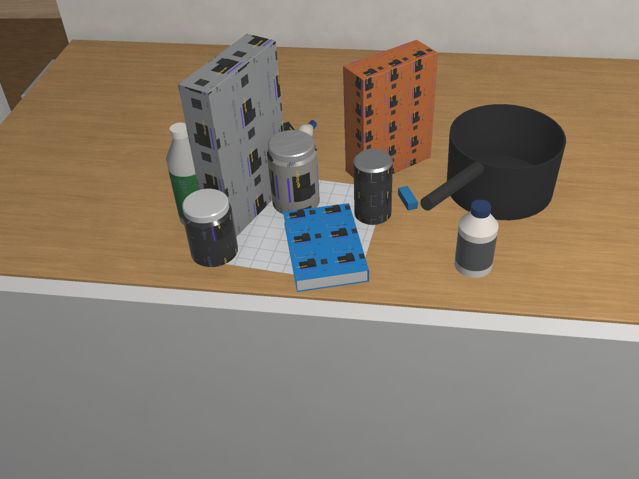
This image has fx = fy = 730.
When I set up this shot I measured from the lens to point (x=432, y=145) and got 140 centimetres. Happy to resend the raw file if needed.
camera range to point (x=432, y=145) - 140 centimetres
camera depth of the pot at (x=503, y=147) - 135 centimetres
